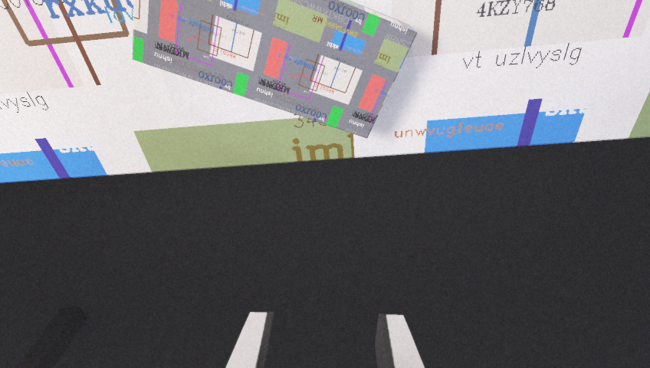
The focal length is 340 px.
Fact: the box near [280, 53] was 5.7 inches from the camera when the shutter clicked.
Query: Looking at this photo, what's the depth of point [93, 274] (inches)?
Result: 40.1 inches
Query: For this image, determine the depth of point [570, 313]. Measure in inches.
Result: 42.5 inches
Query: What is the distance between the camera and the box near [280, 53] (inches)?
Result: 5.7 inches
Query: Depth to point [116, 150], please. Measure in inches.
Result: 7.7 inches
